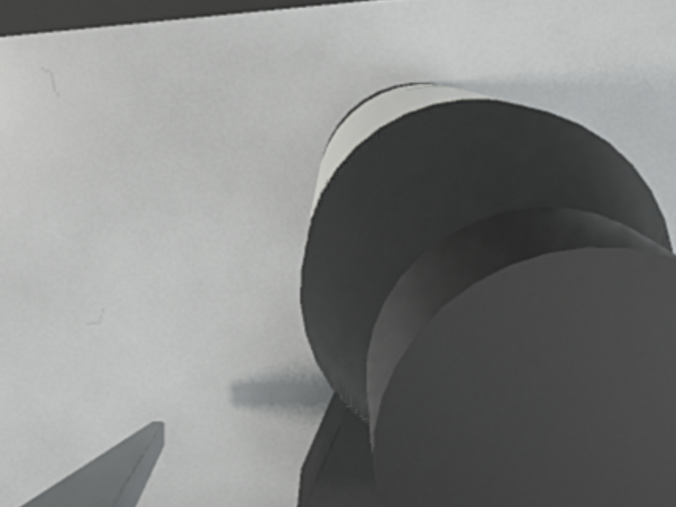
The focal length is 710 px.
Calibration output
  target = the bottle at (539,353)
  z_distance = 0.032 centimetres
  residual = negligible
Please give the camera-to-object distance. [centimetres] I think there's been a mix-up: it looks like 4.9 centimetres, not 0.032 centimetres.
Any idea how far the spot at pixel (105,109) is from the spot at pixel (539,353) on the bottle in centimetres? Looks like 13.4 centimetres.
